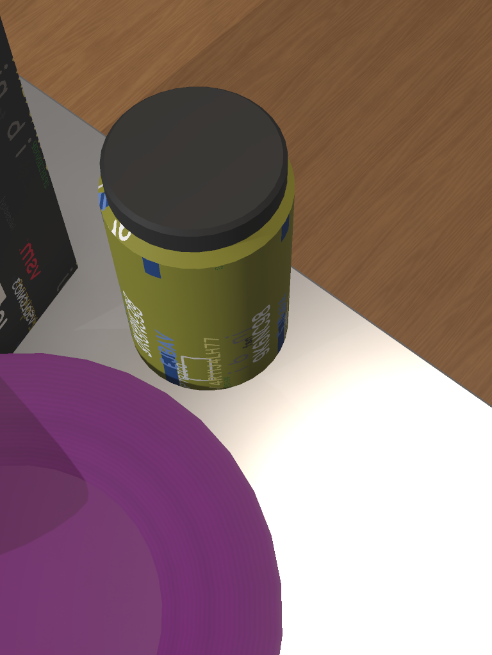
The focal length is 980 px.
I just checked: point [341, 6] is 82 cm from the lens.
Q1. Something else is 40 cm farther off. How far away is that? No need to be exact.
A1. 122 cm

